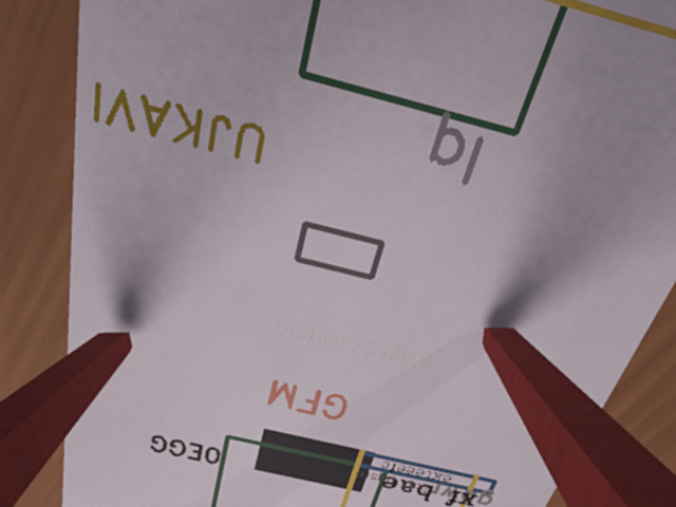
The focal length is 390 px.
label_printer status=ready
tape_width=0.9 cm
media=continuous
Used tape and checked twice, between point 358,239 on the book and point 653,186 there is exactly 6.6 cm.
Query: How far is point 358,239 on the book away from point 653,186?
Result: It comes to 6.6 cm.
